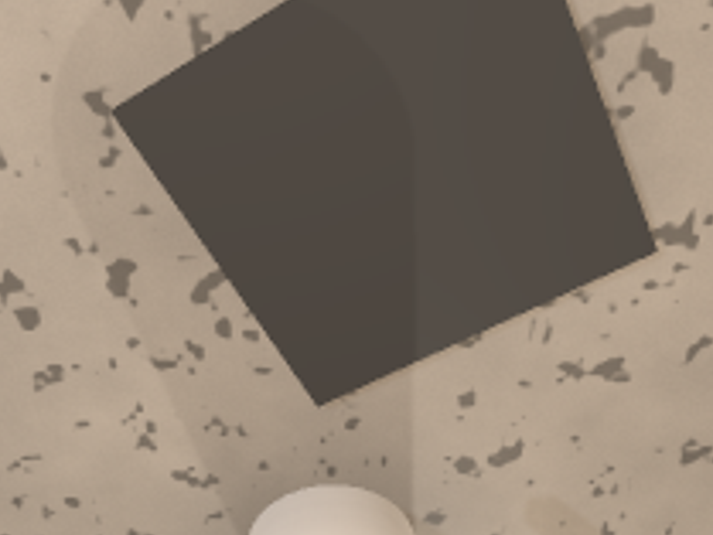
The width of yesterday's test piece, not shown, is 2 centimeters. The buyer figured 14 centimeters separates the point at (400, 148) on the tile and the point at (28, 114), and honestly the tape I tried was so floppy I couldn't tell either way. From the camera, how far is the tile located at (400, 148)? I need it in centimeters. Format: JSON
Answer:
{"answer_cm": 19}
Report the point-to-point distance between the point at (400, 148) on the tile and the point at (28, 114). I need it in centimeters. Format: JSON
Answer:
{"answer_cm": 9}
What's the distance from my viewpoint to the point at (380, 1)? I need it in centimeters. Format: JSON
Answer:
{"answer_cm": 18}
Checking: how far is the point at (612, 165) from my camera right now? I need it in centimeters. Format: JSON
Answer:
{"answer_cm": 20}
